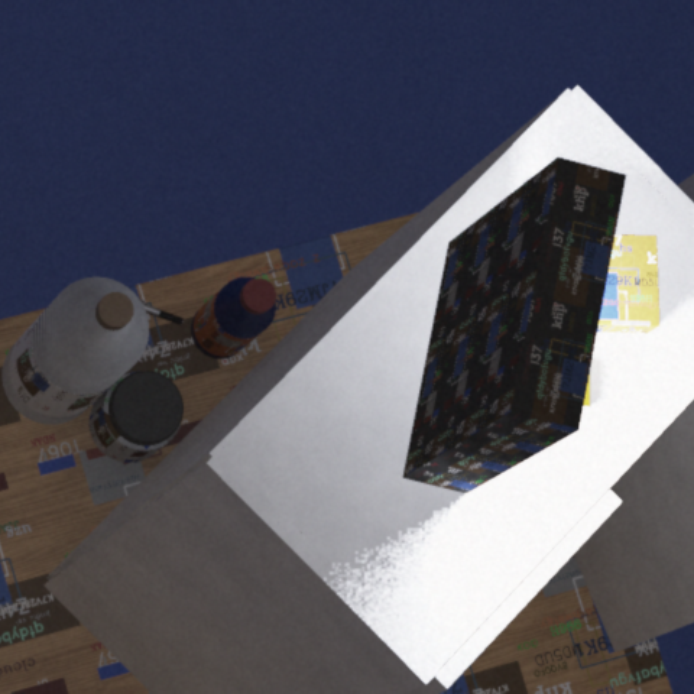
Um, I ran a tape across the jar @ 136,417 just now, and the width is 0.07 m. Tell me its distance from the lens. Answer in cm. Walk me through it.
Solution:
True size = 7.0 cm (as stated)
Edge pixels: (110, 387), (163, 445)
Apparent size = sqrt((163 - 110)**2 + (445 - 387)**2) = 79 px
Focal length ~ 4170 px
Depth = focal length * true size / apparent size = 4170 * 7.0 / 79 = 369.5 cm
